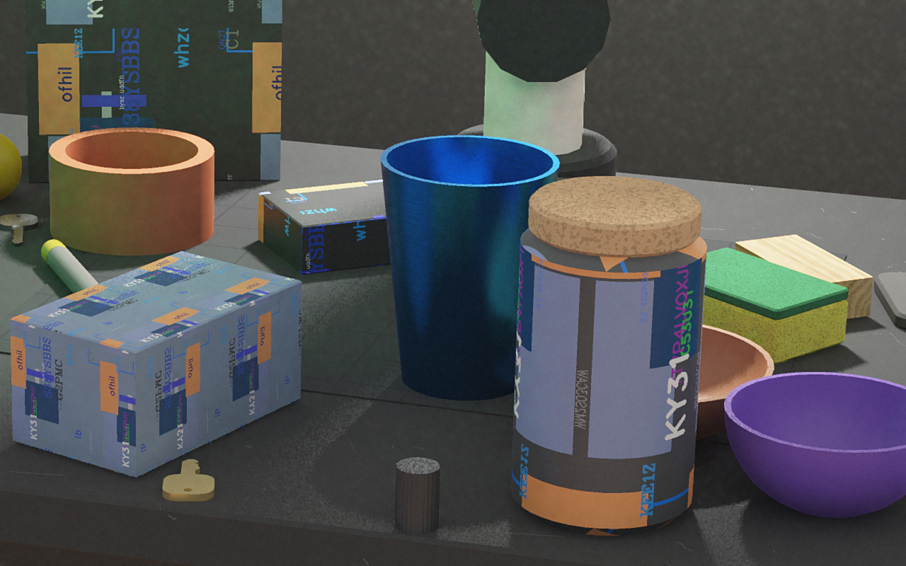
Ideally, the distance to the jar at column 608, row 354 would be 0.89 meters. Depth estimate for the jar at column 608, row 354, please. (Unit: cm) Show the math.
Real size ≈ 8.2 cm
Edge pixels: (516, 350), (700, 361)
Size in pixels = sqrt((700 - 516)^2 + (361 - 350)^2) = 184 px
Focal length ≈ 2990 px
Depth = focal length * real size / size in pixels = 2990 * 8.2 / 184 = 133.2 cm
